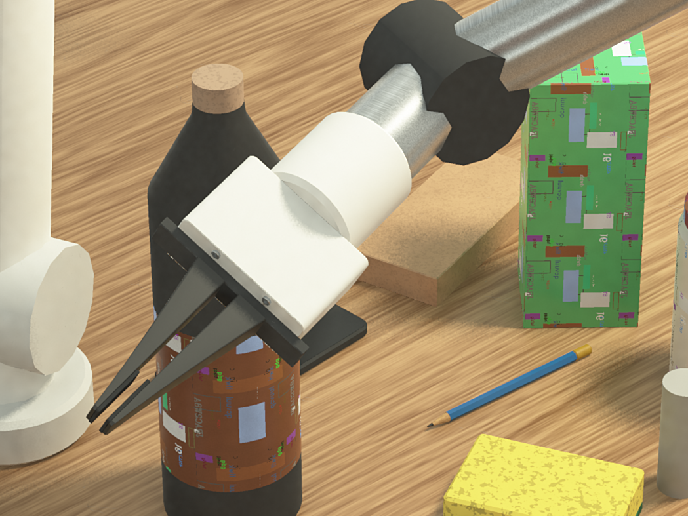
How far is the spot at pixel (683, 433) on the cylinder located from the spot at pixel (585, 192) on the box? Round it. 0.2 m
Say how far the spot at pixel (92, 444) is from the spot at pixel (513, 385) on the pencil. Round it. 0.3 m
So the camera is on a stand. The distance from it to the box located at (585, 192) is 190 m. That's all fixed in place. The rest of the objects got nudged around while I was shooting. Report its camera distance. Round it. Roughly 2.1 m. The 190 m figure must have the wrong number or unit.
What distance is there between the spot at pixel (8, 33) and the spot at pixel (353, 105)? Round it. 0.3 m
